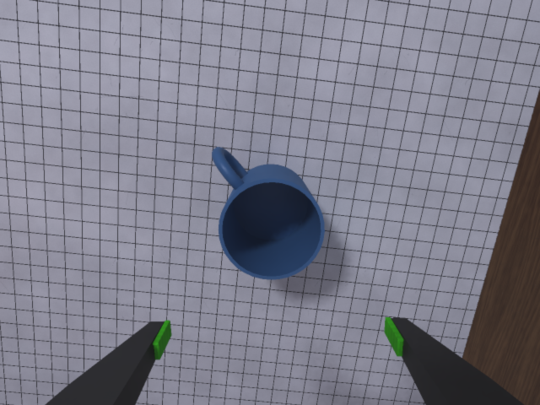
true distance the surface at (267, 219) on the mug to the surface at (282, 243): 1.2 inches
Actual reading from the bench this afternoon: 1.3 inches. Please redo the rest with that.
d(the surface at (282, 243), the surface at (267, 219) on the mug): 1.3 inches
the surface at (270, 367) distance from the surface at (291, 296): 4.2 inches
